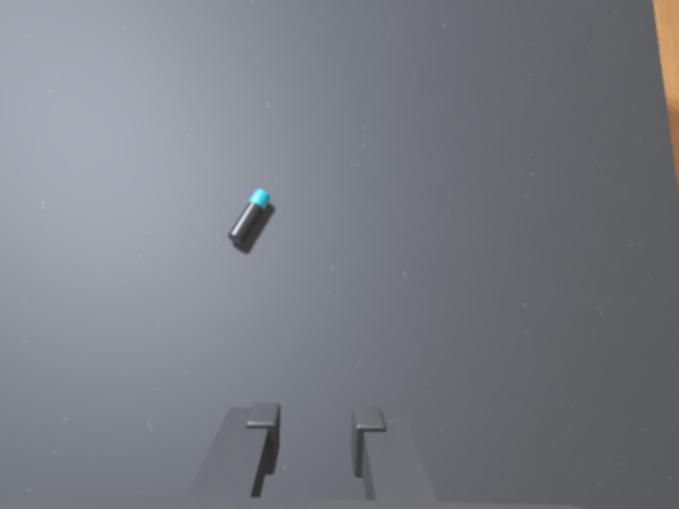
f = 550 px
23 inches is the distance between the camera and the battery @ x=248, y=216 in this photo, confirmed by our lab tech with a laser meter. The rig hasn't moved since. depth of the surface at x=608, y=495 The surface at x=608, y=495 has a depth from the camera of 18.6 inches.
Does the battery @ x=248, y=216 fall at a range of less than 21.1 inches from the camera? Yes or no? No
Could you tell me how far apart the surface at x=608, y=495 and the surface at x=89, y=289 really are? Between the surface at x=608, y=495 and the surface at x=89, y=289, the distance is 20.4 inches.
